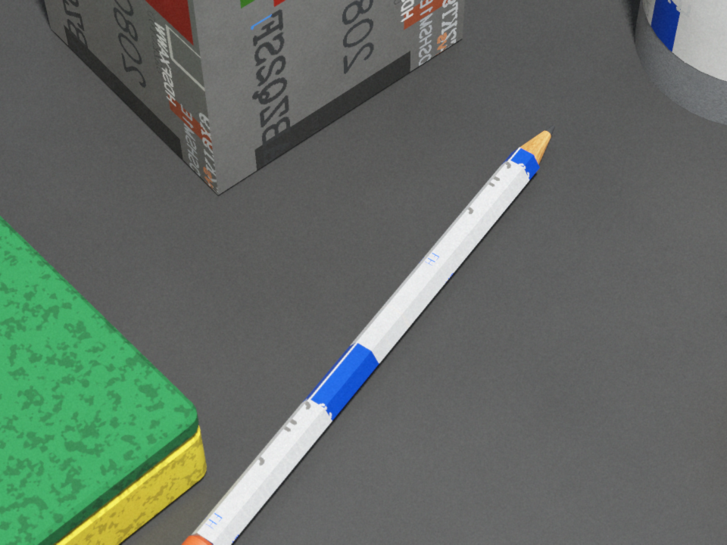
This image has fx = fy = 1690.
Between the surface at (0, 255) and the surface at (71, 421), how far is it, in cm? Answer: Taking depth into account, the surface at (71, 421) and the surface at (0, 255) are 4.5 centimetres apart.
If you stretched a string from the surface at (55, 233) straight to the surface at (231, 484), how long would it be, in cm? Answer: Going straight from the surface at (55, 233) to the surface at (231, 484) covers 7.8 centimetres.
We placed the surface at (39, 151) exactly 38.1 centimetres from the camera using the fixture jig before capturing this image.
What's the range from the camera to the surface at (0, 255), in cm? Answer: Along the camera's viewing axis, the surface at (0, 255) is 33.5 centimetres out.
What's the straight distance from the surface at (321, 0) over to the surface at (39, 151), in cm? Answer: From the surface at (321, 0) to the surface at (39, 151) it is 7.7 centimetres.
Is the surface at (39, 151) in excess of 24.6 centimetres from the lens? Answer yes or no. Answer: yes
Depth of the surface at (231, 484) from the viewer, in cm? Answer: The surface at (231, 484) is at a depth of 33.2 centimetres.
